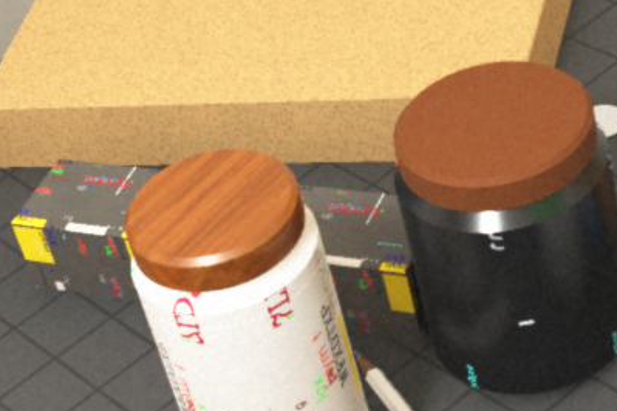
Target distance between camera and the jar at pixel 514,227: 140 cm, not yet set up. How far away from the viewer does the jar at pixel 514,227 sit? Approximately 70.9 cm
